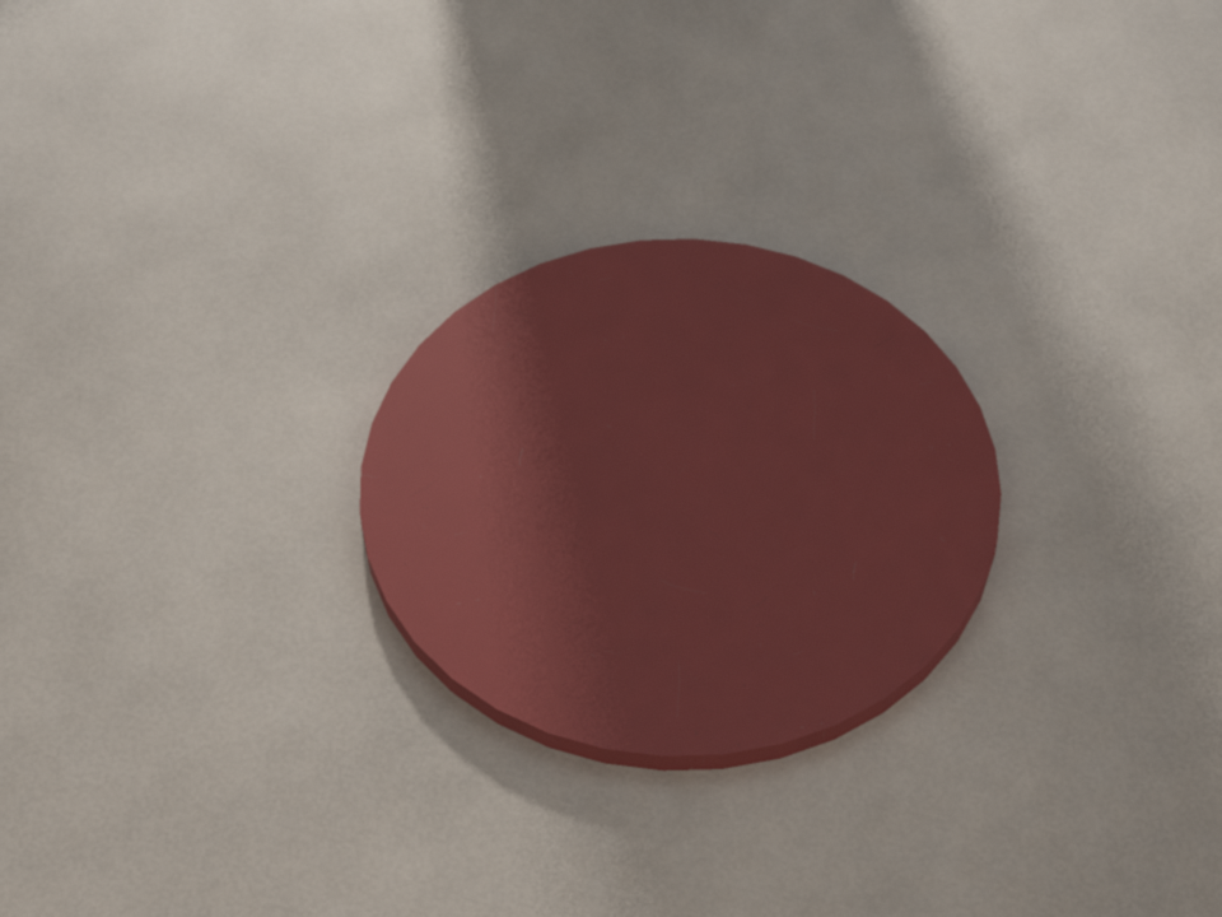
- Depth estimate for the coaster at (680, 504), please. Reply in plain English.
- The depth of the coaster at (680, 504) is 17.2 inches.
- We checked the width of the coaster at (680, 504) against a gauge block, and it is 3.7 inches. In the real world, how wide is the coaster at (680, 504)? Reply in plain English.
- Edge to edge, the coaster at (680, 504) spans 3.7 inches.
